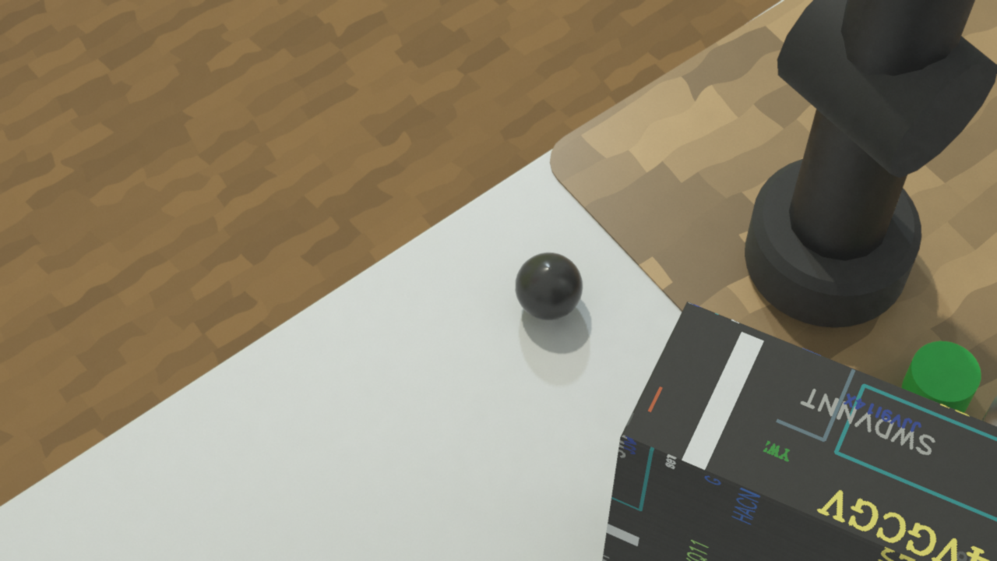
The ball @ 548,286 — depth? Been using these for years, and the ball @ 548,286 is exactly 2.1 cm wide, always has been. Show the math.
True size ≈ 2.1 cm (given)
Edge pixels: (515, 286), (582, 286)
Size in the image = 582 − 515 = 67 px
Focal length ≈ 1660 px
Depth = focal length × true size / size in the image = 1660 × 2.1 / 67 = 52.0 cm
